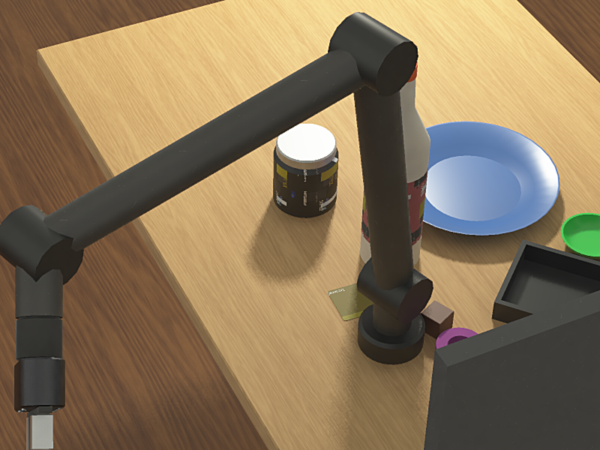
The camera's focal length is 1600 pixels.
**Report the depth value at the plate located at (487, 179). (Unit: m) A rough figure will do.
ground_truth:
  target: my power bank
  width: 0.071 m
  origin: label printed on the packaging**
That's 2.1 m.

